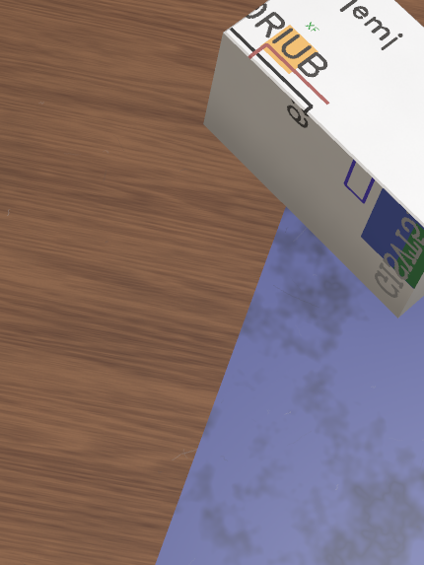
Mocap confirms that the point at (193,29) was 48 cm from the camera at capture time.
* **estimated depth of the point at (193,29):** 48 cm.
